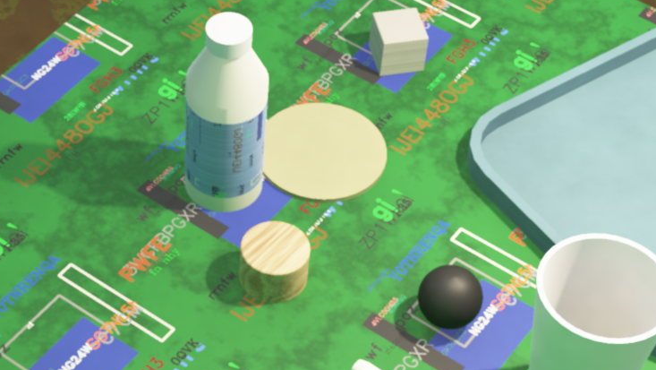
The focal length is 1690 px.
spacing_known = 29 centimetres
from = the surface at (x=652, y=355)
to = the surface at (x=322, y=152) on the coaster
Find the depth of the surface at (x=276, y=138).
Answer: Approx. 130.2 centimetres
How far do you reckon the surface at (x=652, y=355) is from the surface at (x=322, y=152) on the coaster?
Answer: 29 centimetres
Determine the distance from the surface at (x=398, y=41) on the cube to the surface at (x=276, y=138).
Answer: Approx. 12.6 centimetres
